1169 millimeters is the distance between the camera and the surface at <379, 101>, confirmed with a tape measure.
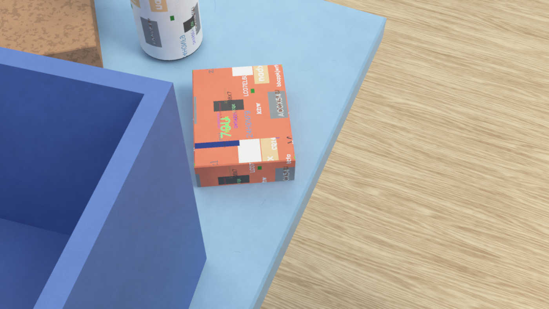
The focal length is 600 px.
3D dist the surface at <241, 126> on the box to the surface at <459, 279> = 723 millimeters
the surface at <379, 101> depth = 1169 millimeters
